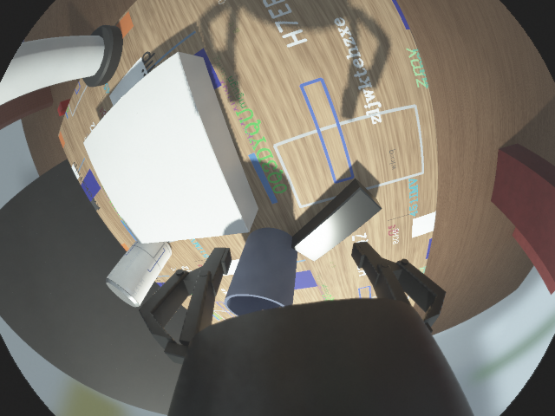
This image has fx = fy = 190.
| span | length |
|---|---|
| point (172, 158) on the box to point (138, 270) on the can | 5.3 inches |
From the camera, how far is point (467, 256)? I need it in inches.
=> That's 32.7 inches.
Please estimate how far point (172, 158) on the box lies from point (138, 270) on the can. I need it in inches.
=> The stated value is 5.3 inches.
